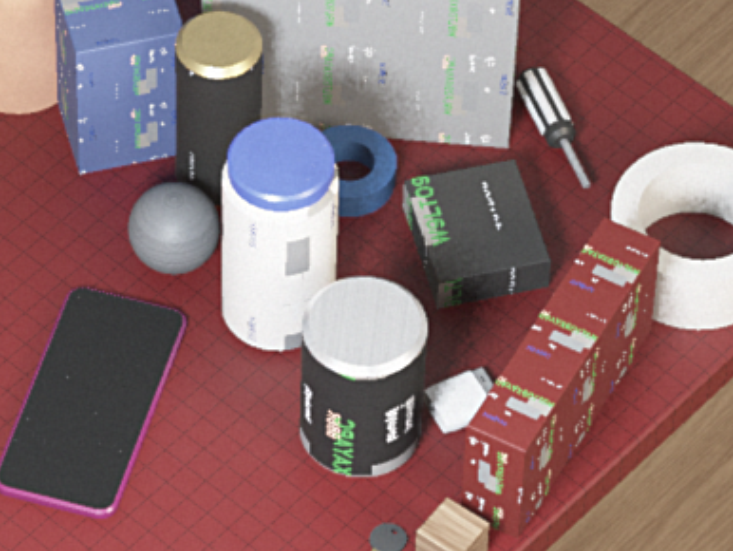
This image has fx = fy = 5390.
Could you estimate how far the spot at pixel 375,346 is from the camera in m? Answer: 3.16 m
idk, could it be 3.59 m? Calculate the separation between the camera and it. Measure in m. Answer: 3.16 m
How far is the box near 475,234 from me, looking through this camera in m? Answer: 3.32 m
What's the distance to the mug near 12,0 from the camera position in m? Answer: 3.32 m
